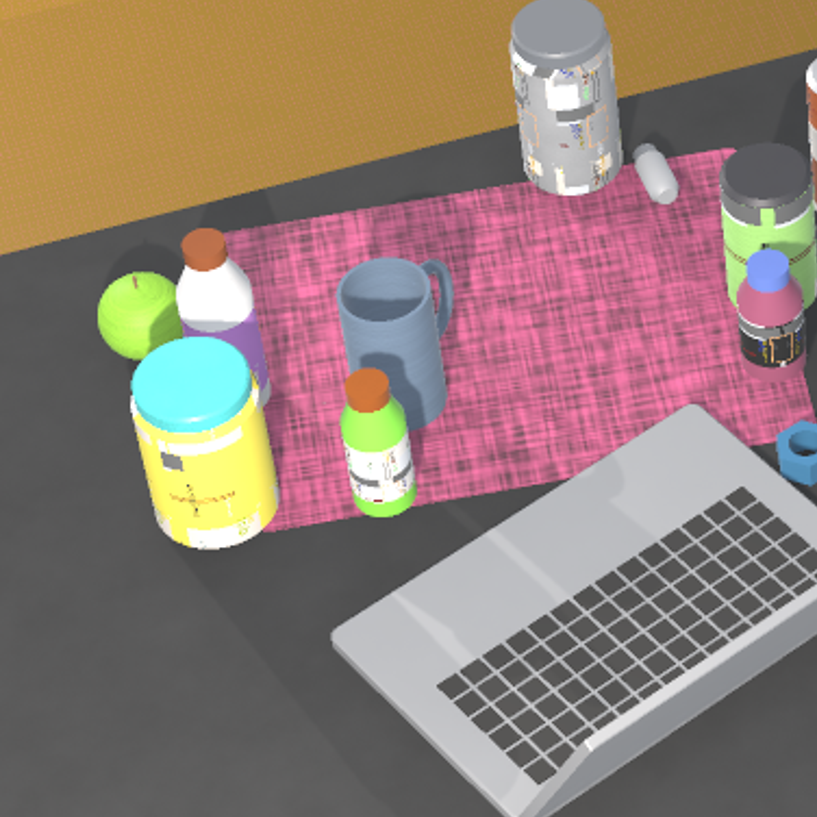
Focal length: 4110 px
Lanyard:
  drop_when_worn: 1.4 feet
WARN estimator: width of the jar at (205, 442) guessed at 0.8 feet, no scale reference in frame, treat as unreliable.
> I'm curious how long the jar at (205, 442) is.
0.5 feet.
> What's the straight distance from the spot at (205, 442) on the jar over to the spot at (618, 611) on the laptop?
1 foot.
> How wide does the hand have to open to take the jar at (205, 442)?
0.3 feet.
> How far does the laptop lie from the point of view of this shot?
9.1 feet.
